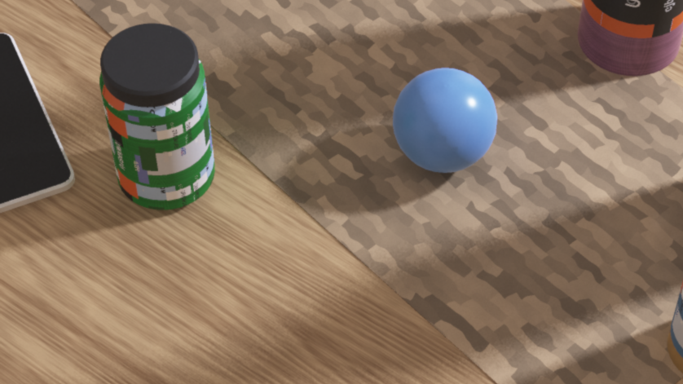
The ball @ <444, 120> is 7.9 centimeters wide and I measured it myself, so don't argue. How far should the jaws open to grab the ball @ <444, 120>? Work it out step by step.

Real size ≈ 7.9 cm (from the question)
So the width is 7.9 cm.
